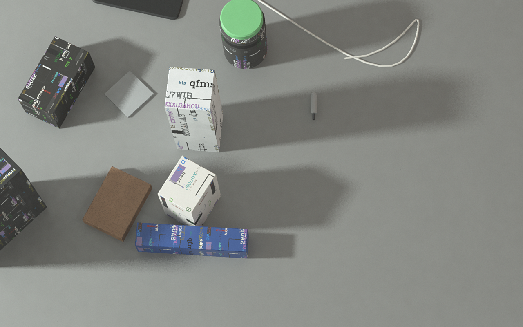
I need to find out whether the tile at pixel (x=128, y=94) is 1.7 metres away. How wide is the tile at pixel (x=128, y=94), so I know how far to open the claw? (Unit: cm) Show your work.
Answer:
Distance ≈ 237.2 cm
Edges: (116, 106), (141, 82)
Apparent size = √((141 − 116)² + (106 − 82)²) = 35 px
Focal length ≈ 1370 px
Real size = distance × apparent size / focal length = 237.2 × 35 / 1370 = 6.1 cm
